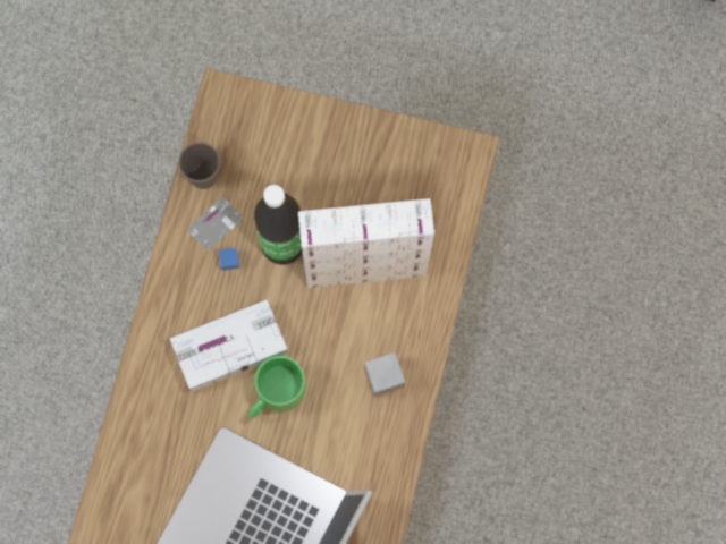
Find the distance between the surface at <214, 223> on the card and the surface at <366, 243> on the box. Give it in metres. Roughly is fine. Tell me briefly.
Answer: 0.4 m
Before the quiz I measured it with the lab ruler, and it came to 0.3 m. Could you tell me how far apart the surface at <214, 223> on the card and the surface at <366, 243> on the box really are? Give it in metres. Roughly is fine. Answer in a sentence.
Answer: It comes to 0.3 m.
